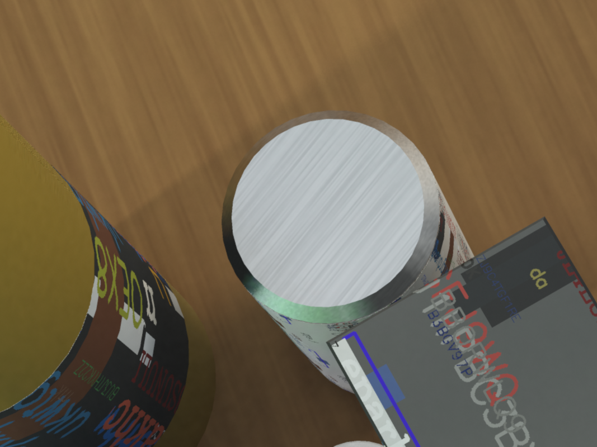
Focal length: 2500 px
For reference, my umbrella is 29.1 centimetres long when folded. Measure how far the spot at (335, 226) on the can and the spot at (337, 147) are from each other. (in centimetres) 2.4 centimetres.
